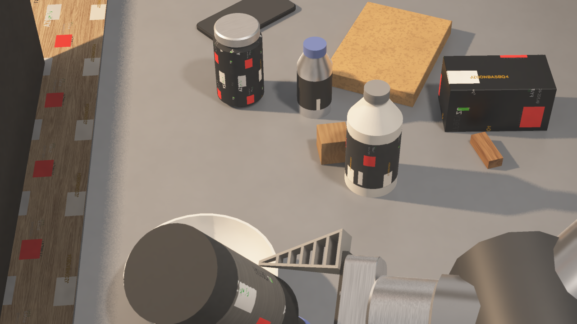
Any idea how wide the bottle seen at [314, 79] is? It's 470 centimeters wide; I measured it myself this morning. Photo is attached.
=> Roughly 4.6 centimeters. The 470 centimeters figure must have the wrong number or unit.
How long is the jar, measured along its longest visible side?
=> Estimated 12.6 centimeters.
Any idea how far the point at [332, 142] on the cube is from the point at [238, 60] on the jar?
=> Approximately 16.7 centimeters.
